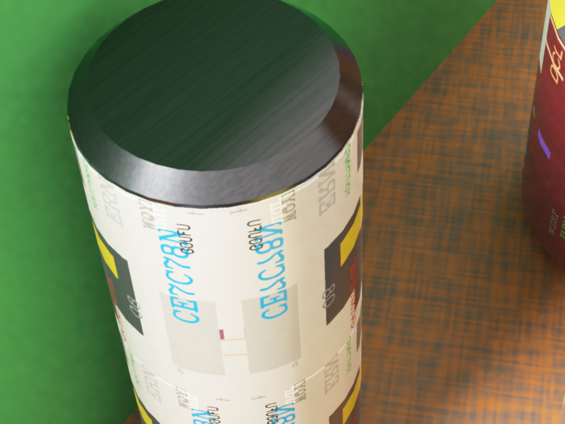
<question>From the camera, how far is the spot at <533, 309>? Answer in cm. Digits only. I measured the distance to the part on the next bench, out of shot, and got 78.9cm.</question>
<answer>36.1</answer>
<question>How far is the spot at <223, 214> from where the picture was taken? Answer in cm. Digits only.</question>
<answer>22.2</answer>
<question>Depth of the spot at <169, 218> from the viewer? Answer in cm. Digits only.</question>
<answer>22.5</answer>
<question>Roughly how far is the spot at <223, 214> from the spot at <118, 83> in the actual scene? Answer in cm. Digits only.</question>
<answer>3.2</answer>
